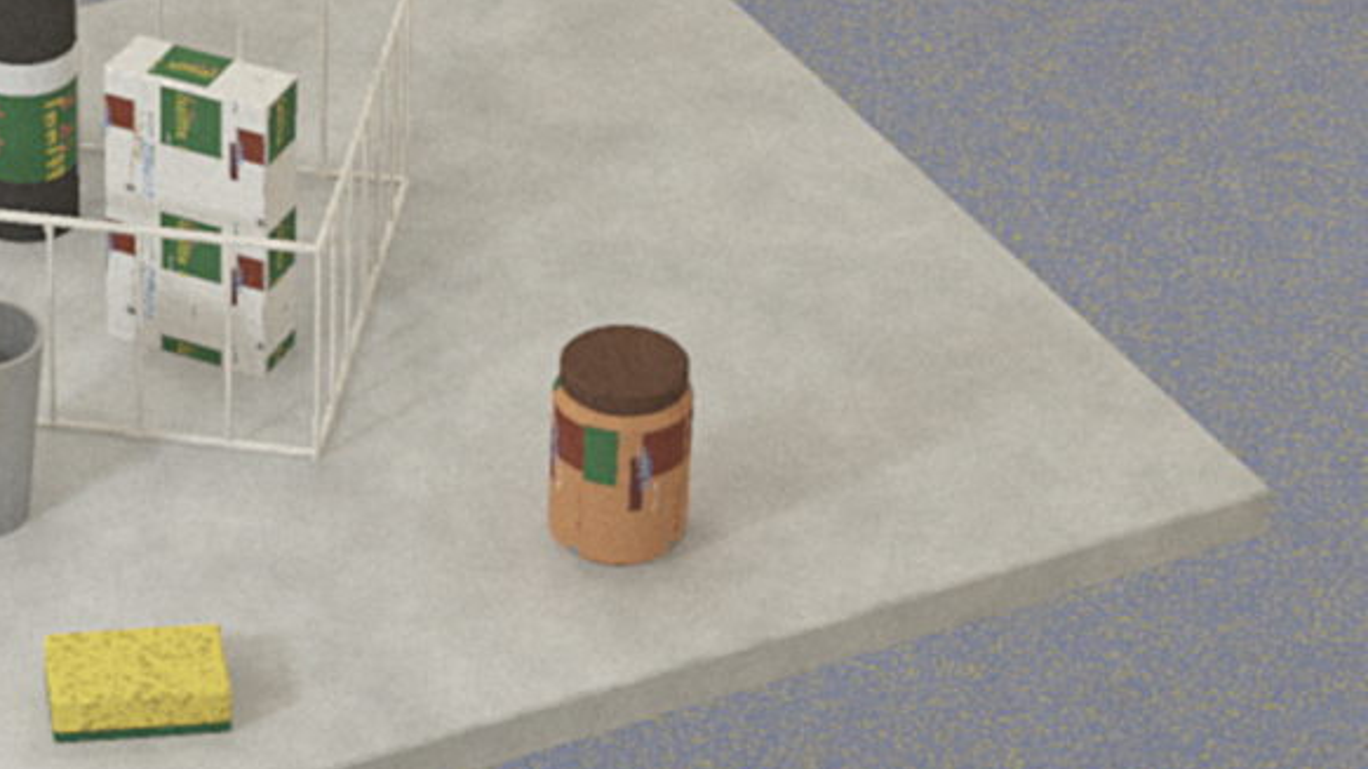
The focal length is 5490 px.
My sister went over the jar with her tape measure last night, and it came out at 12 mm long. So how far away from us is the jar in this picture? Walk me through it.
12 mm can't be right, so I'll go by the picture.
Physical span ≈ 12.2 cm
Endpoints: (616, 565), (625, 326)
Span in pixels = sqrt((625 - 616)^2 + (565 - 326)^2) = 239 px
Depth = focal length * physical span / span in pixels = 5490 * 12.2 / 239 = 280.2 cm
